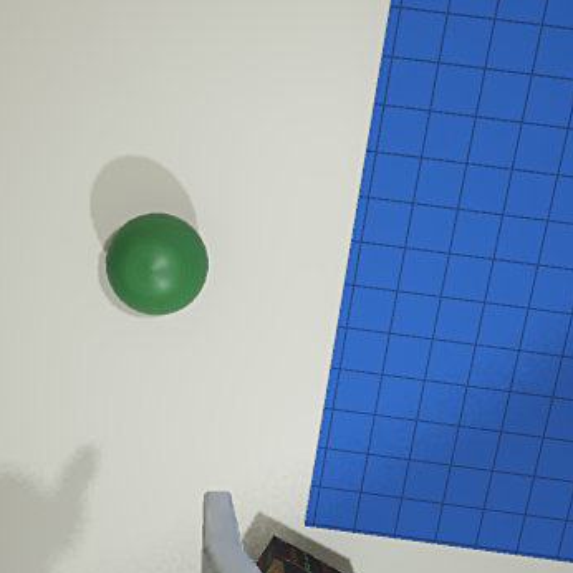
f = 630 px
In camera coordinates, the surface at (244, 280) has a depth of 44.5 cm.
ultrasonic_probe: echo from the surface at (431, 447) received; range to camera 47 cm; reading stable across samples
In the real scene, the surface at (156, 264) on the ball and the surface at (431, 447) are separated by 24.4 cm, point to point.
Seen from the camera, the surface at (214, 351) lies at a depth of 45.1 cm.
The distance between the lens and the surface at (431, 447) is 47 cm.
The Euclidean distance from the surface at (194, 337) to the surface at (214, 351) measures 1.8 cm.
